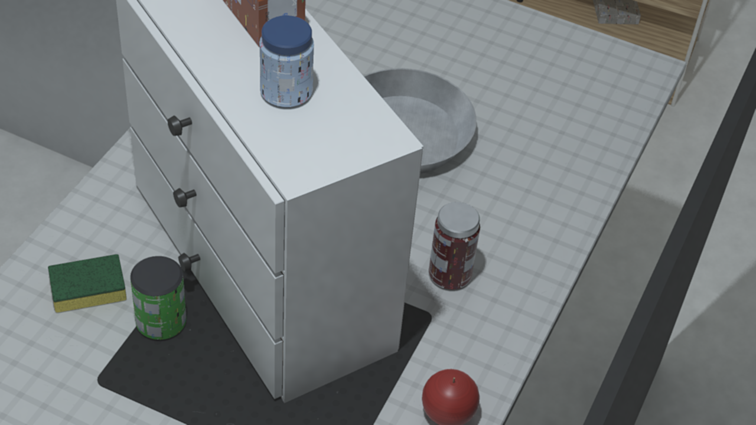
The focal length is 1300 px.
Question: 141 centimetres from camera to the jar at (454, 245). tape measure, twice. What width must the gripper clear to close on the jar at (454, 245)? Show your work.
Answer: Depth = 141.0 cm (from the question)
Edge pixels: (432, 241), (476, 249)
Size in the image = sqrt((476 - 432)^2 + (249 - 241)^2) = 45 px
Physical size = depth * size in the image / focal length = 141.0 * 45 / 1300 = 4.9 cm
